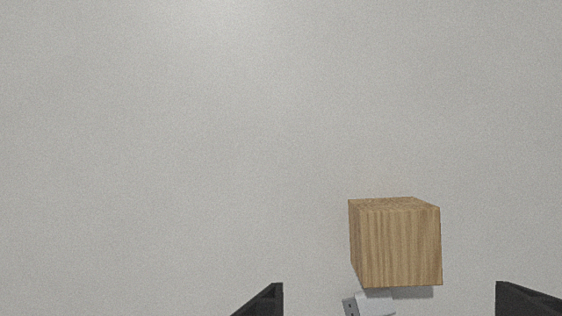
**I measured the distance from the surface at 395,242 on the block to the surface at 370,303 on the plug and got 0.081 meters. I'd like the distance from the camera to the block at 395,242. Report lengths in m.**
0.241 meters

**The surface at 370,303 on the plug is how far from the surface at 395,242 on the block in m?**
0.081 meters

